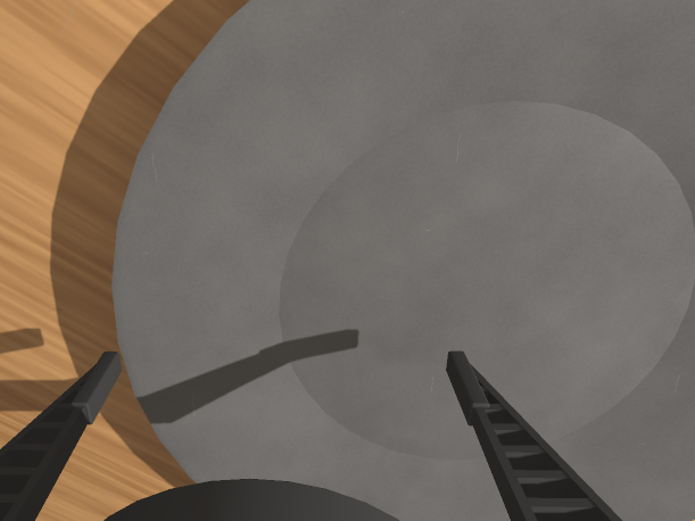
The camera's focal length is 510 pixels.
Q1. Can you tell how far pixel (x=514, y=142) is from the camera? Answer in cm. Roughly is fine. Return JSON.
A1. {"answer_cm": 17}

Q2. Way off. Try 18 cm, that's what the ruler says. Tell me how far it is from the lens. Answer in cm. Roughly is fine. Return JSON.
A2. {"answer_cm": 18}

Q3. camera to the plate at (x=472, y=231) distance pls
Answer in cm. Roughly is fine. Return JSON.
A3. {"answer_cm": 19}

